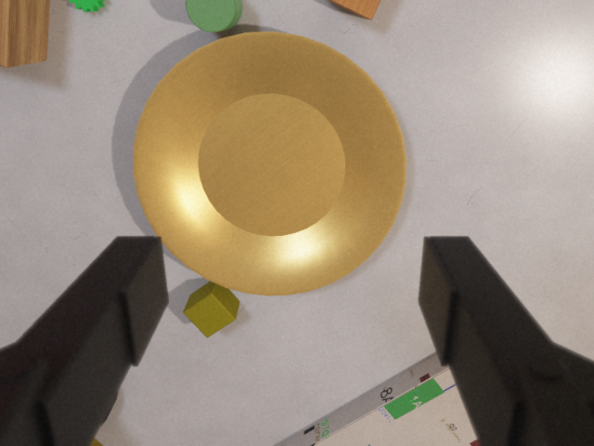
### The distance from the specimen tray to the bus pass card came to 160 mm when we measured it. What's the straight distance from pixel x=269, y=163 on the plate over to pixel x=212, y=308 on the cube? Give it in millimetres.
117 mm.

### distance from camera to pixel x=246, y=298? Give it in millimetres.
422 mm.

